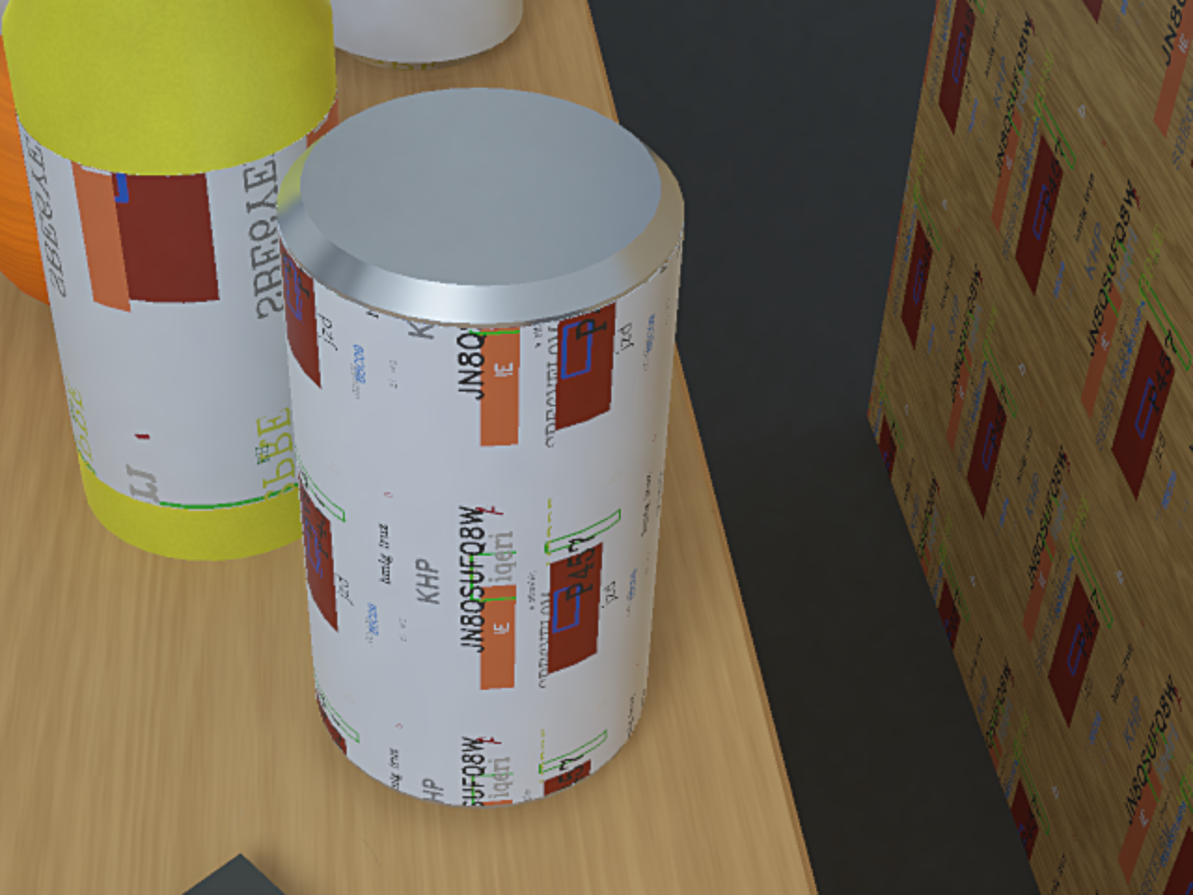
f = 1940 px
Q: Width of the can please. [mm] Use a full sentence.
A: Measured across, the can comes to 63 millimeters.
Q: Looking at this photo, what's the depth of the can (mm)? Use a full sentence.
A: The camera is separated from the can by 303 millimeters.
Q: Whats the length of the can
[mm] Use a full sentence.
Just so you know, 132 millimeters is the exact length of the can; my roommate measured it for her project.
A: The overall length of the can works out to 132 millimeters.
